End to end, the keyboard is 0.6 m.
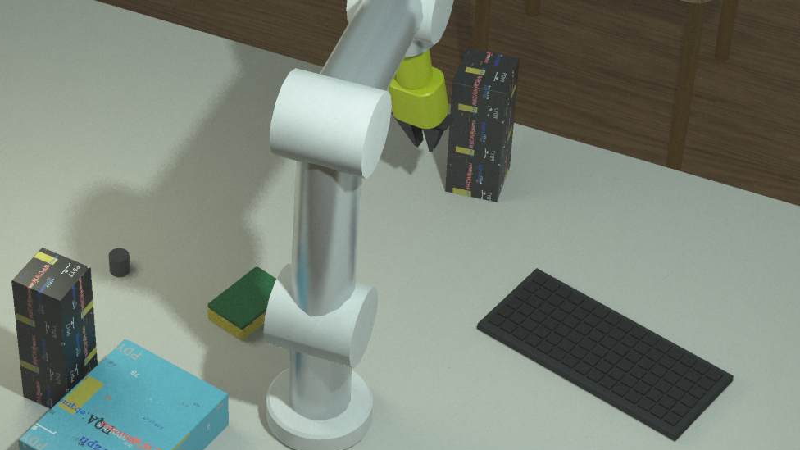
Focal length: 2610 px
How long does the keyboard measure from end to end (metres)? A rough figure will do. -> 0.6 m.
